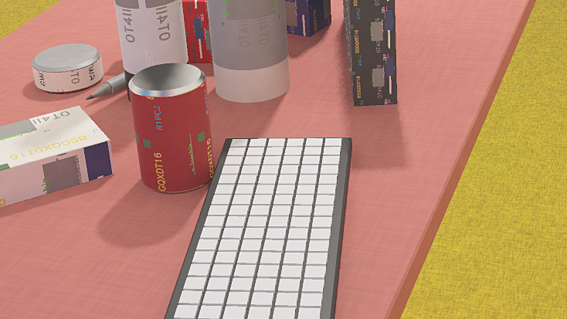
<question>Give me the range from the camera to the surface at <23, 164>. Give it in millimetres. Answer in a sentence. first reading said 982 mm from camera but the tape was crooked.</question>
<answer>The distance between the lens and the surface at <23, 164> is 993 mm.</answer>
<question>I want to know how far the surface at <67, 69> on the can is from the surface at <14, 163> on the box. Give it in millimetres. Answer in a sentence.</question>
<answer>A string stretched from the surface at <67, 69> on the can to the surface at <14, 163> on the box would measure 252 mm.</answer>
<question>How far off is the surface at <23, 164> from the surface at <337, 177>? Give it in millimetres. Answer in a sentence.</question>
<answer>The straight-line distance between the surface at <337, 177> and the surface at <23, 164> is 302 mm.</answer>
